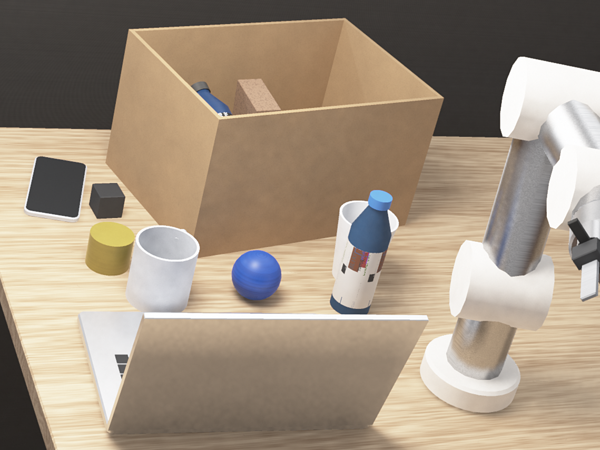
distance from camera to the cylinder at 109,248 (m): 1.9
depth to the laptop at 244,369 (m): 1.6
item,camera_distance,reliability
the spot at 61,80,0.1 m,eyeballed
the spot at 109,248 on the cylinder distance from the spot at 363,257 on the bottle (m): 0.3
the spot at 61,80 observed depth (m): 2.4
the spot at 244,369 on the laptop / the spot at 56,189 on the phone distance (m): 0.6
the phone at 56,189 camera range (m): 2
